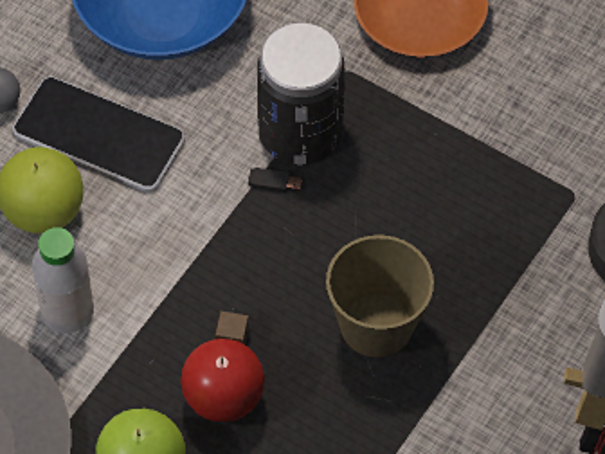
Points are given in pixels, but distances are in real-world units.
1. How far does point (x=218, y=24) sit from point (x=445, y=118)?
0.8 ft
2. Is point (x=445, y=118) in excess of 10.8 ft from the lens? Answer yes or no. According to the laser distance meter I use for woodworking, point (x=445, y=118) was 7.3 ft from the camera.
No
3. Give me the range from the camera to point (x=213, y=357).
6.6 ft
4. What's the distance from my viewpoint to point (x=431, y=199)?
7.2 ft
